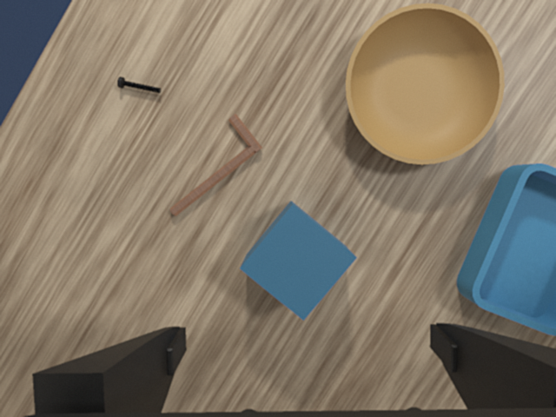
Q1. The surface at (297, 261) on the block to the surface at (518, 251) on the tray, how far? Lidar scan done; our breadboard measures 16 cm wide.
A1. 16.1 cm

